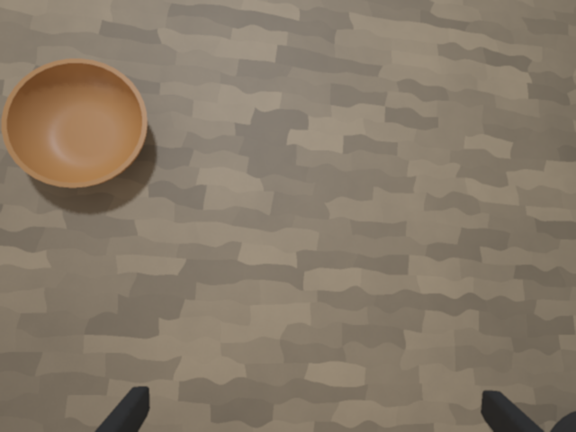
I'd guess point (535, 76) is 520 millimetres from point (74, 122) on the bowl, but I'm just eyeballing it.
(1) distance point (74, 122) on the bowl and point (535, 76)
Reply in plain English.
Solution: The distance from point (74, 122) on the bowl to point (535, 76) is 370 millimetres.
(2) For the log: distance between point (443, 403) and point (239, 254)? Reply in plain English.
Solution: The Euclidean distance from point (443, 403) to point (239, 254) measures 182 millimetres.
